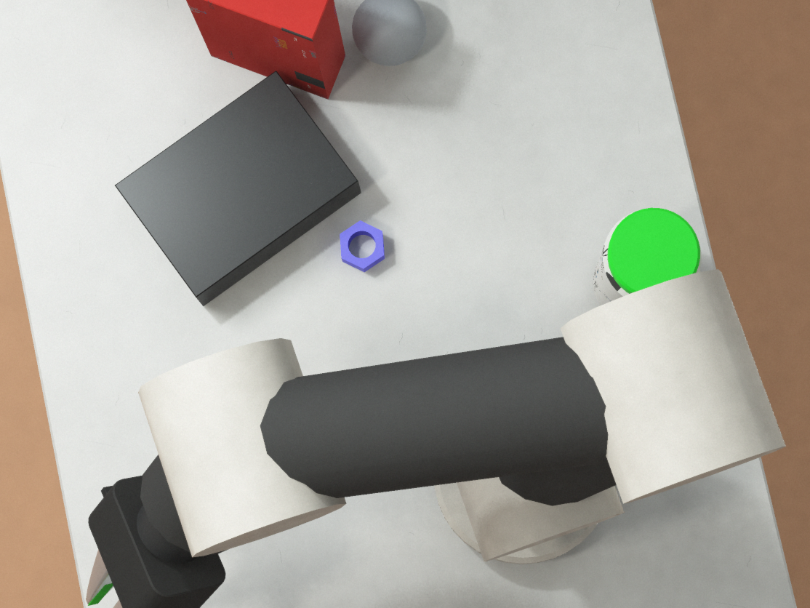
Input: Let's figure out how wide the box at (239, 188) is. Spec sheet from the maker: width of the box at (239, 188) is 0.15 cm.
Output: About 0.15 m, going by the photo. Is 0.15 cm a typo?
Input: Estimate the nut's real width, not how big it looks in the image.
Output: 0.03 m
